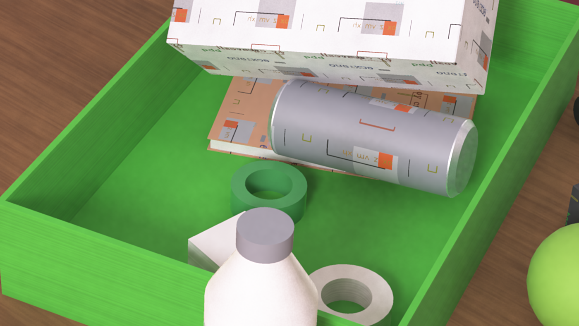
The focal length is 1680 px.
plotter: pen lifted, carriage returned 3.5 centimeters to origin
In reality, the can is 5.2 centimeters wide.
